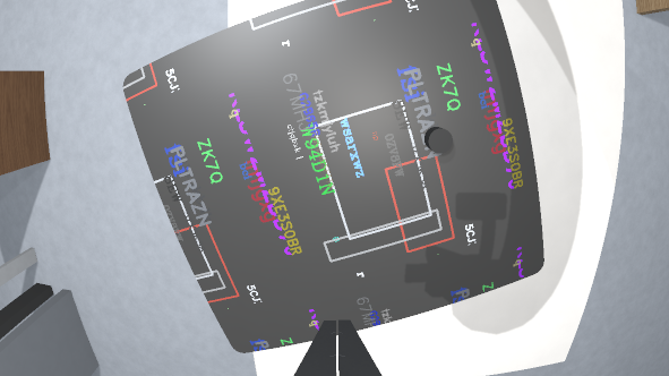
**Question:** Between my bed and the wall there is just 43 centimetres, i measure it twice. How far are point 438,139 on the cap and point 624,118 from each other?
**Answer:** 155.7 centimetres

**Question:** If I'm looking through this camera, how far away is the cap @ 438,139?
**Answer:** 35.3 centimetres

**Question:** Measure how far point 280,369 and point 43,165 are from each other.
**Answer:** 167.7 centimetres

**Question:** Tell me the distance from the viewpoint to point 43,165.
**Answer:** 135.2 centimetres

